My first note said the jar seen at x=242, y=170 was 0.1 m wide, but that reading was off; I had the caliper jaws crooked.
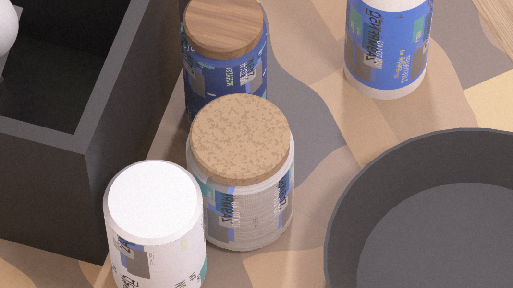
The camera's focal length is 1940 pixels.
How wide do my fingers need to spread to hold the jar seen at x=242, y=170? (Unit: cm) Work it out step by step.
Distance ≈ 146.8 cm
Opposite edges: (189, 172), (293, 172)
Size in pixels = 293 − 189 = 104 px
Real size = distance × size in pixels / focal length = 146.8 × 104 / 1940 = 7.9 cm
